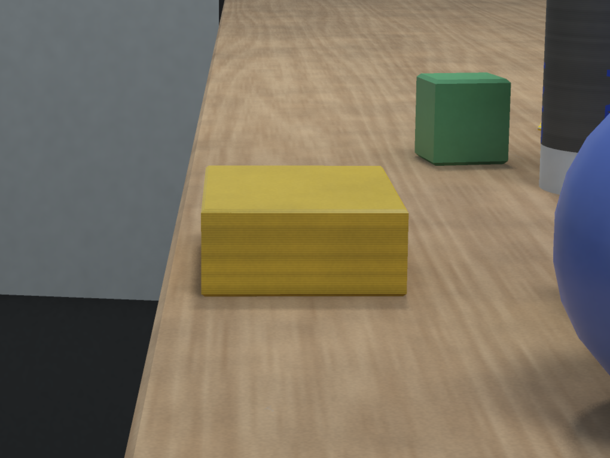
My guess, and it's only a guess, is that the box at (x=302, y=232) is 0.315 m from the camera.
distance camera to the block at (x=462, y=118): 0.567 m.
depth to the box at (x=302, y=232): 0.372 m.
